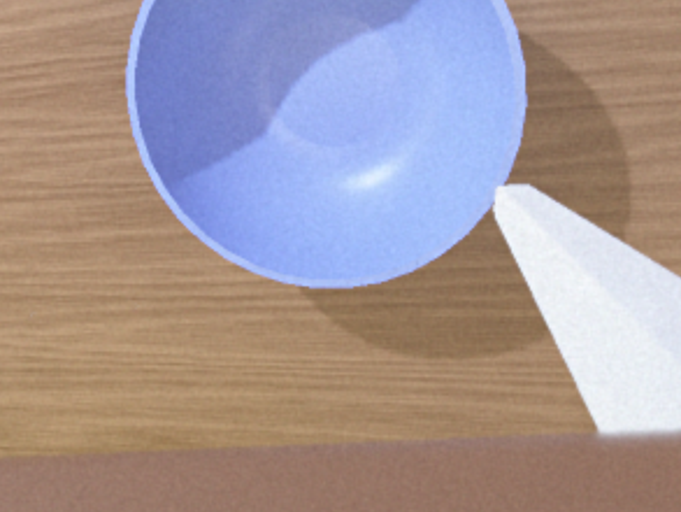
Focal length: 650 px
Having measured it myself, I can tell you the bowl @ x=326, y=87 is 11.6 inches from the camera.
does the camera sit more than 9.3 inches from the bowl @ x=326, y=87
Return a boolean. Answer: True
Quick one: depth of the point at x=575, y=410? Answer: Depth: 13.7 inches.
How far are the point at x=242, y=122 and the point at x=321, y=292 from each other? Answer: It comes to 3.9 inches.
